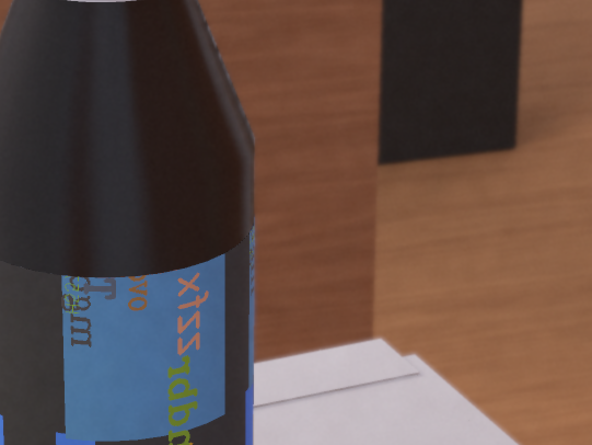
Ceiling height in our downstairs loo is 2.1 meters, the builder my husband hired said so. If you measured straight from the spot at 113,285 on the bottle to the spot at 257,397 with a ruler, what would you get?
Roughly 0.142 meters.
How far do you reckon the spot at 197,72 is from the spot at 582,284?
Roughly 3.118 meters.
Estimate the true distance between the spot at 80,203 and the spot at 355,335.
Roughly 1.573 meters.
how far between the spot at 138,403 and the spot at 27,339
Roughly 0.02 meters.
